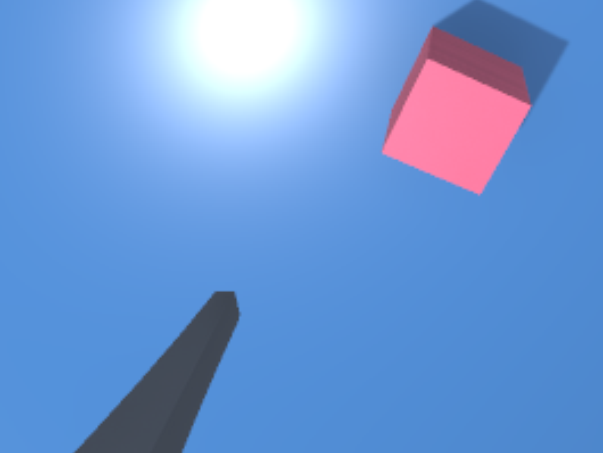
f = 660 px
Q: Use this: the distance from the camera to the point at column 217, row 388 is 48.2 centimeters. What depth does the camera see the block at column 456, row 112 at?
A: 27.3 centimeters.
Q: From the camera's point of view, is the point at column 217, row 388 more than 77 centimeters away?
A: No.
